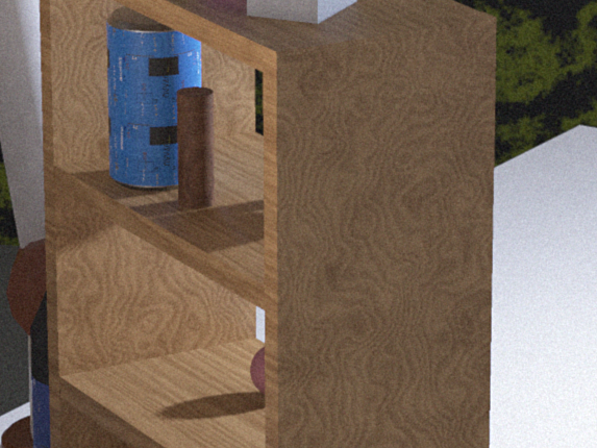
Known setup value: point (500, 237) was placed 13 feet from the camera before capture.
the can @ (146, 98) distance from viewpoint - 9.4 feet
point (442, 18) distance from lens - 8.8 feet
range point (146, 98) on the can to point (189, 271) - 0.7 feet
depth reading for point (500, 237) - 13 feet
